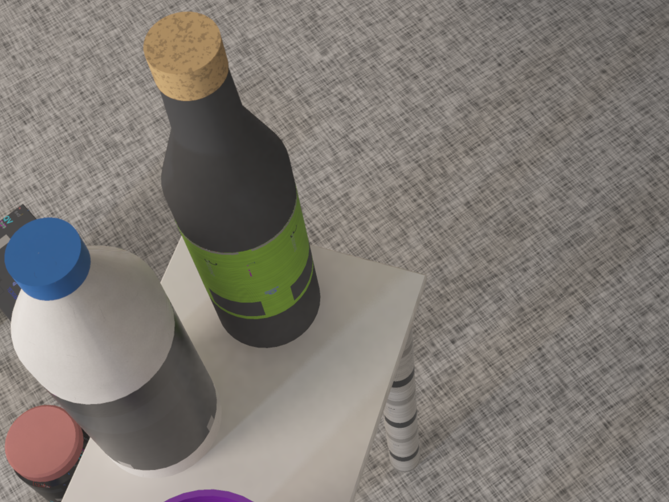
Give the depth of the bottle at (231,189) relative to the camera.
0.459 m

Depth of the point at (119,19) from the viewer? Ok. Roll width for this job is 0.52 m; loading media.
1.1 m

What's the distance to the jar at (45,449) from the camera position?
0.787 m

